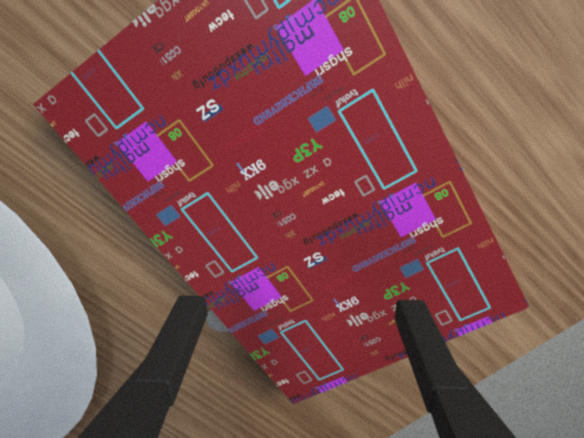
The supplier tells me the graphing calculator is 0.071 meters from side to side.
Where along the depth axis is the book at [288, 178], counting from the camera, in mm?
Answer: 180 mm
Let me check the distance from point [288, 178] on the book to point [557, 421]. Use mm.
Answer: 1642 mm
